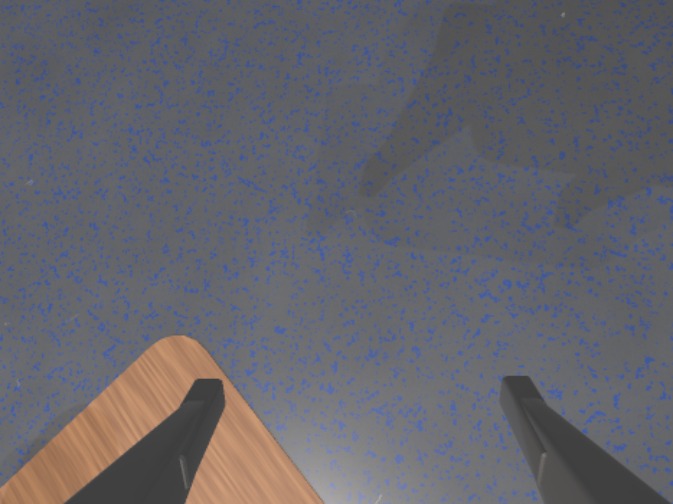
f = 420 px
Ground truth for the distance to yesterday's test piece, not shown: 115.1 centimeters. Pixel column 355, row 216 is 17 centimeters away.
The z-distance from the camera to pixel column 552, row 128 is 16 centimeters.
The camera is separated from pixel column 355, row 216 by 17 centimeters.
